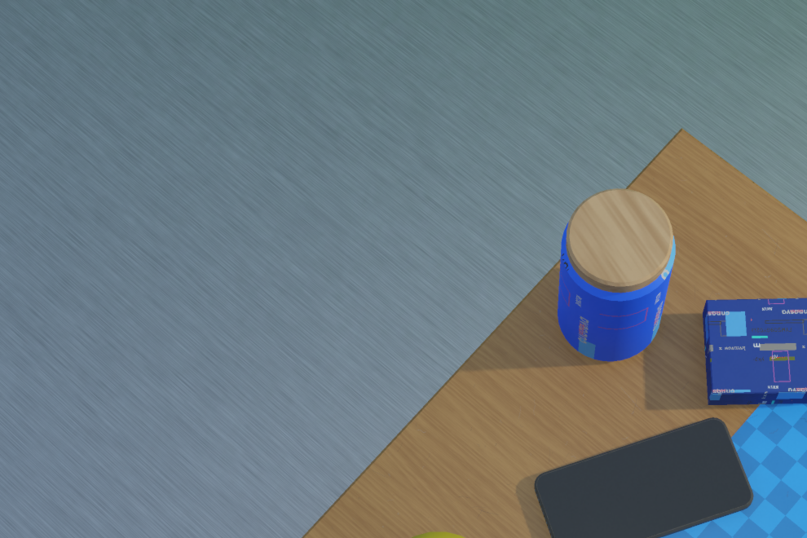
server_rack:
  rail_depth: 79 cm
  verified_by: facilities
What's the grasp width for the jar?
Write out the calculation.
Distance from the camera ≈ 106.1 cm
Edges: (560, 270), (669, 279)
Span in pixels = √((669 − 560)² + (279 − 270)²) = 109 px
Focal length ≈ 1610 px
Real span = distance from the camera × span in pixels ÷ focal length = 106.1 × 109 ÷ 1610 = 7.2 cm
